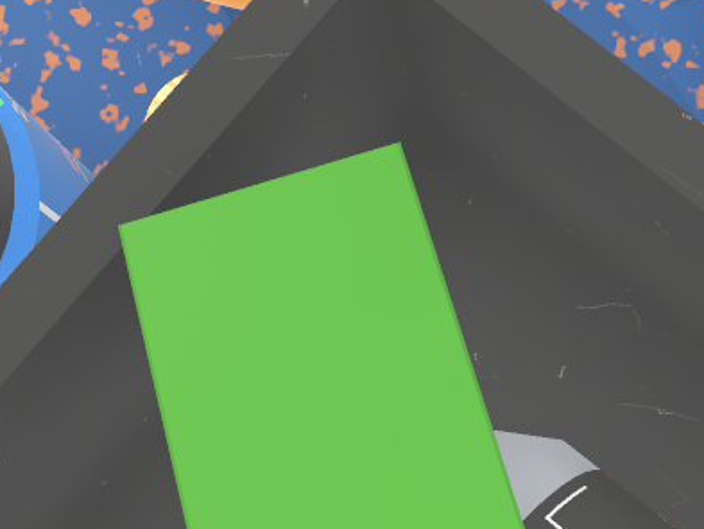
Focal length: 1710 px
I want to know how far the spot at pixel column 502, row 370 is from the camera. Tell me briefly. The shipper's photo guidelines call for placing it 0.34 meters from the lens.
The camera is 0.414 meters from the spot at pixel column 502, row 370.

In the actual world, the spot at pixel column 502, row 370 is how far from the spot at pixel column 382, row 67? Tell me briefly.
I get 0.088 meters.

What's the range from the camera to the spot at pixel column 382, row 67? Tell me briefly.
Roughly 0.367 meters.

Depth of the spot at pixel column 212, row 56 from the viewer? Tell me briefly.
0.313 meters.

